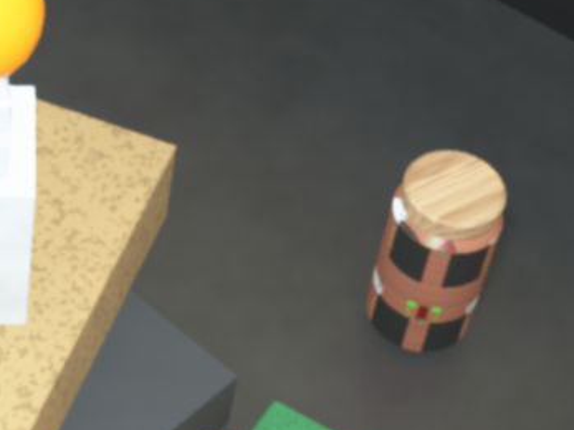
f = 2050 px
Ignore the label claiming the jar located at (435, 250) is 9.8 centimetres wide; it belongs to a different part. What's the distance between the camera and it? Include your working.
Actual span ≈ 6.0 cm
Opposite edges: (384, 233), (487, 268)
Apparent span = √((487 - 384)² + (268 - 233)²) = 109 px
Distance from the camera = focal length · actual span / apparent span = 2050 · 6.0 / 109 = 112.8 cm
